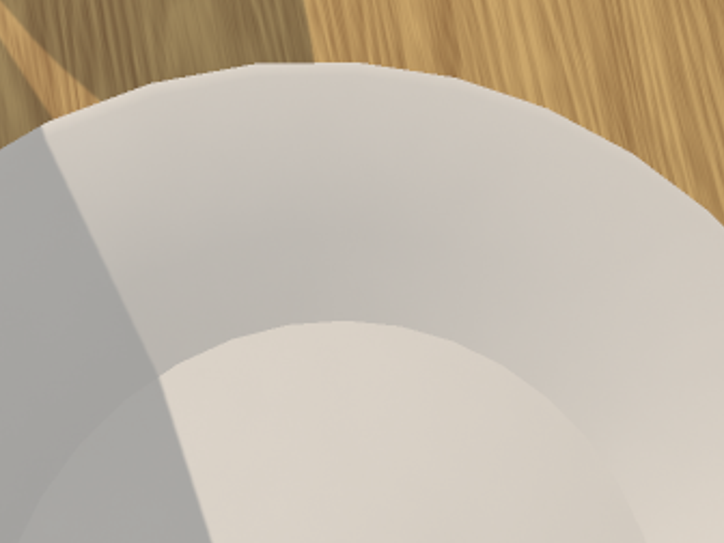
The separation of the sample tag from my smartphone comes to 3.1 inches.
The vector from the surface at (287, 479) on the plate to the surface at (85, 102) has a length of 3.8 inches.
